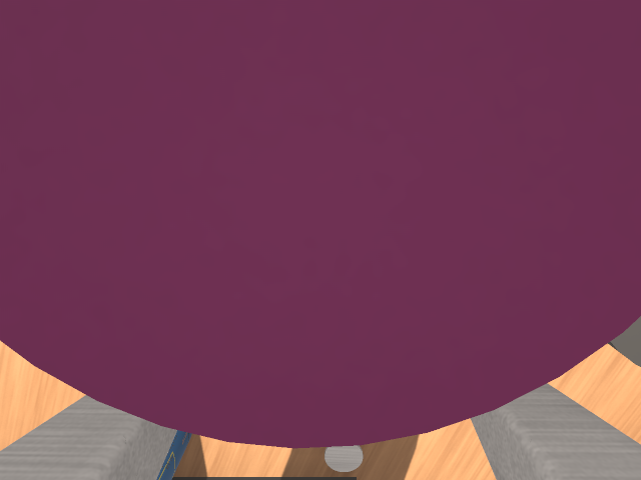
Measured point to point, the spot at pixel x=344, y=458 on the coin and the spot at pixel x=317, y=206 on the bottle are 23.6 cm apart.
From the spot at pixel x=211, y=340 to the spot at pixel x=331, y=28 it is 1.1 cm.
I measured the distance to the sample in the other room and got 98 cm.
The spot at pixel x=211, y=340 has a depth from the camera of 1.3 cm.
